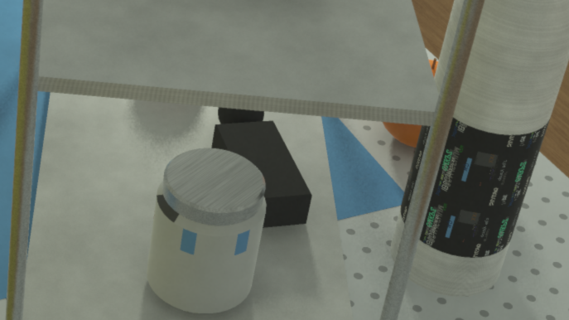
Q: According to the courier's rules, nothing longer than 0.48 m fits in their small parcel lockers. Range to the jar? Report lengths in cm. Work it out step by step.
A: True size ≈ 7.5 cm
Edges: (153, 223), (260, 238)
Size in pixels = √((260 − 153)² + (238 − 223)²) = 108 px
Focal length ≈ 1330 px
Distance = focal length × true size / size in pixels = 1330 × 7.5 / 108 = 92.4 cm
